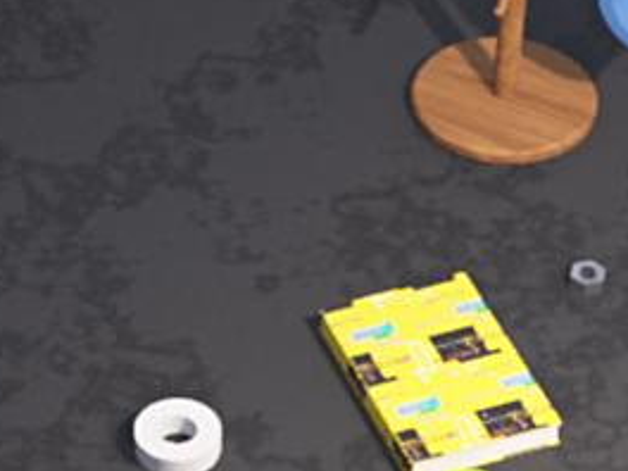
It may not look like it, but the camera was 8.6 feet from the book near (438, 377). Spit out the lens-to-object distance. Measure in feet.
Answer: 8.6 feet
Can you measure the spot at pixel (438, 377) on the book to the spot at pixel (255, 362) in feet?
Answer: 0.5 feet
